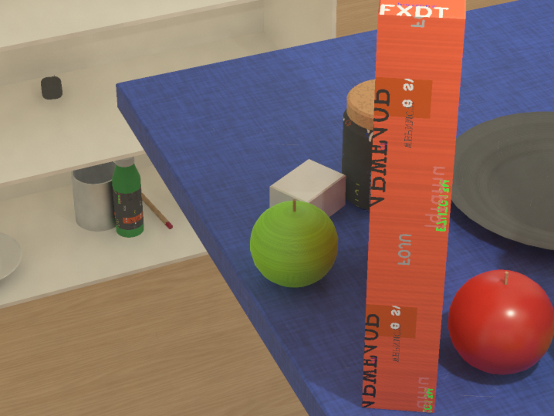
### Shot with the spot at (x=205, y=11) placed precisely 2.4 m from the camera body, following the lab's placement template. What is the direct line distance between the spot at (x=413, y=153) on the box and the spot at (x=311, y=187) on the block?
~0.306 m.

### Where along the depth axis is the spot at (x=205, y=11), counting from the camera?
2.4 m.

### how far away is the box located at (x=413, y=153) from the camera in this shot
~0.923 m.

